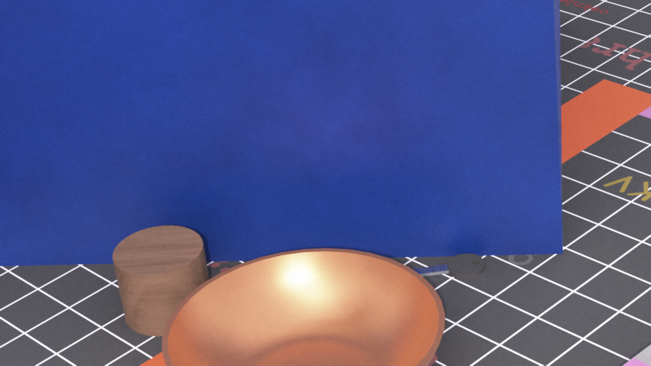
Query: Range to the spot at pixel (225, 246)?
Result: 35.3 in.
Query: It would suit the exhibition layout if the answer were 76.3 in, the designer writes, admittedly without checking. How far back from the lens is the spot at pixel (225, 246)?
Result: 35.3 in.
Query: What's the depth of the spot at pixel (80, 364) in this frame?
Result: 32.7 in.
